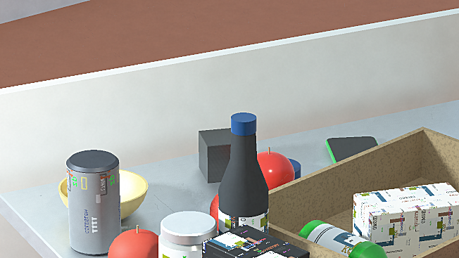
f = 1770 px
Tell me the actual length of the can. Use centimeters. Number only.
13
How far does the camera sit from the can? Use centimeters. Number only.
221
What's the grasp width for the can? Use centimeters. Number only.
6
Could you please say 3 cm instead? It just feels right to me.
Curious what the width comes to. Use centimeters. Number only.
6
